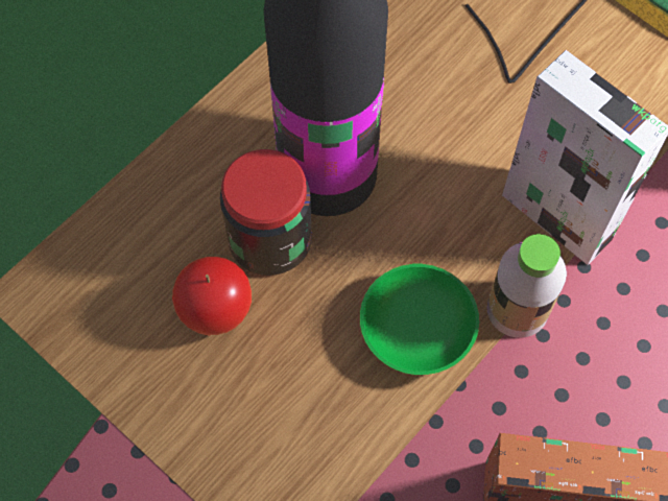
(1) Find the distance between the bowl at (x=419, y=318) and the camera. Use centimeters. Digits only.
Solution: 91.9
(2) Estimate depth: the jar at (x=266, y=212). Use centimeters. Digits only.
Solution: 85.3
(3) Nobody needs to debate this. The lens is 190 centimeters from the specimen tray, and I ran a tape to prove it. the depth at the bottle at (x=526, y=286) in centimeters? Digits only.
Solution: 83.9
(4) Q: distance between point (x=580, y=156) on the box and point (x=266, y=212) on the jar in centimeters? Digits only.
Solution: 24.4
